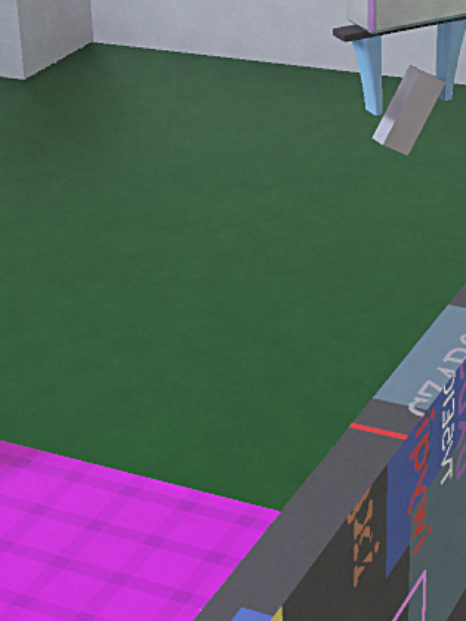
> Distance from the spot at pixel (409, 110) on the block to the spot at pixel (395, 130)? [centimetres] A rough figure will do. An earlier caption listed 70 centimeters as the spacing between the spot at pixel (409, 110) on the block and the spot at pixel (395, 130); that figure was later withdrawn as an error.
about 2 centimeters
